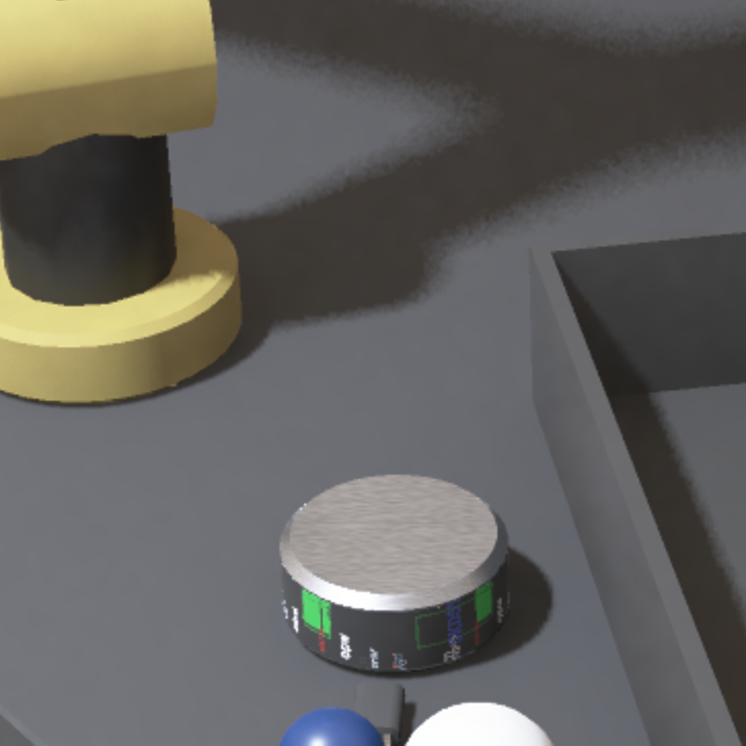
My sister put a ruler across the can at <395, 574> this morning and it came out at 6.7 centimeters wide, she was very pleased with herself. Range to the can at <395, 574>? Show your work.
True span = 6.7 cm (as stated)
Opposite edges: (282, 574), (508, 574)
Apparent span = 508 − 282 = 226 px
Focal length ≈ 2900 px
Depth = focal length × true span / apparent span = 2900 × 6.7 / 226 = 86.0 cm
